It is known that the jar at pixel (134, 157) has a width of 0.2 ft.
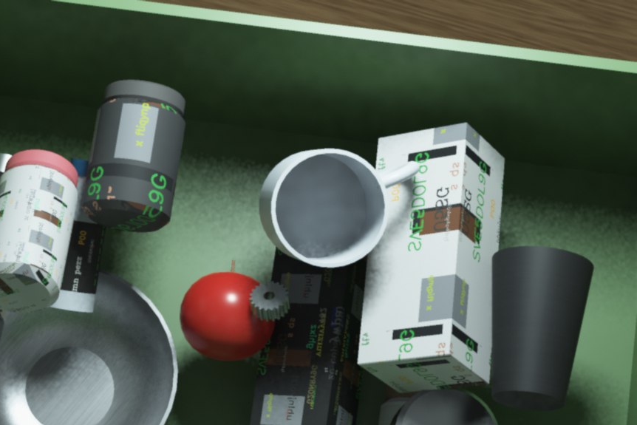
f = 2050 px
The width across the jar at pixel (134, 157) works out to 0.2 ft.
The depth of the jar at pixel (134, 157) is 4.6 ft.
